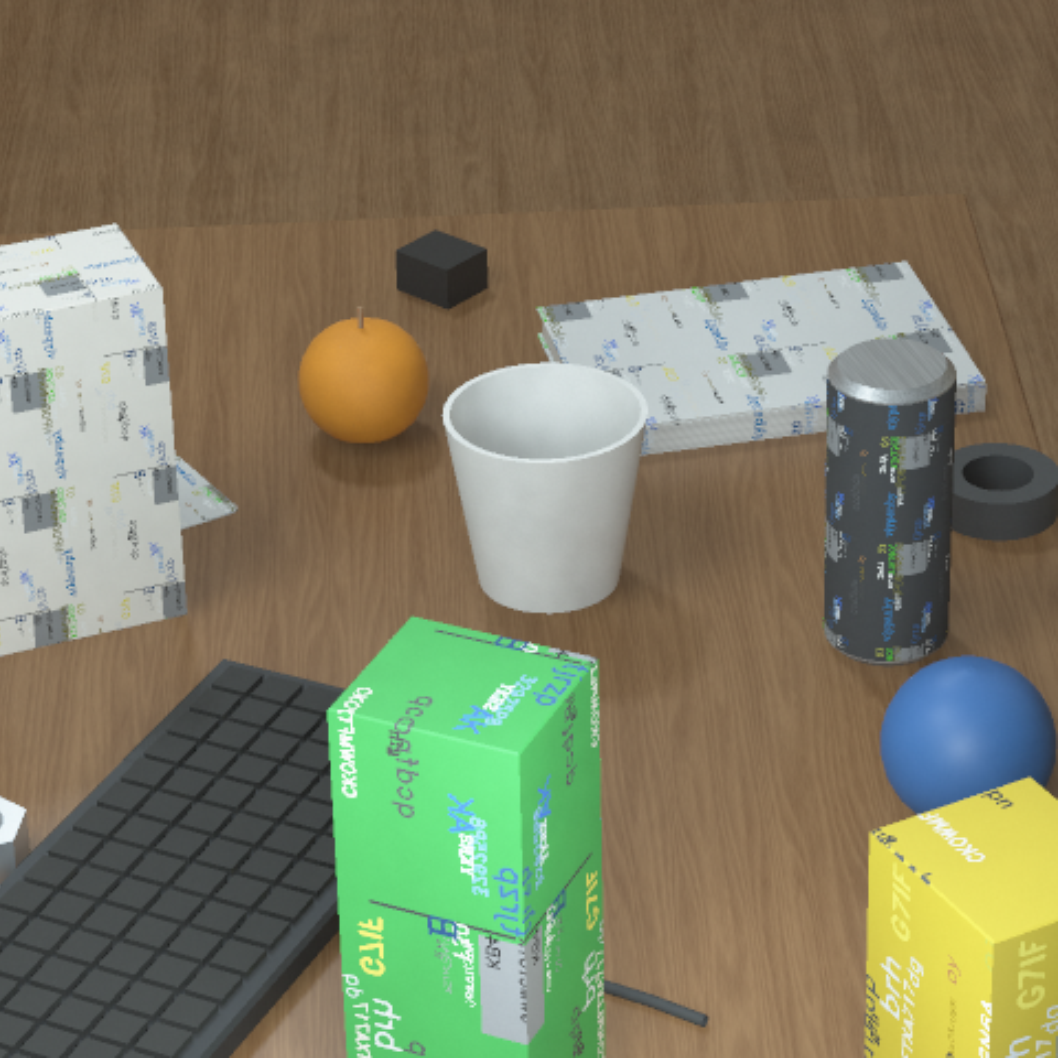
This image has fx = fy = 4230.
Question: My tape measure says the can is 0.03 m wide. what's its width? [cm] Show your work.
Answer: Physical size = 3.0 cm (given)
No estimate is needed, so the answer is 3.0 cm.
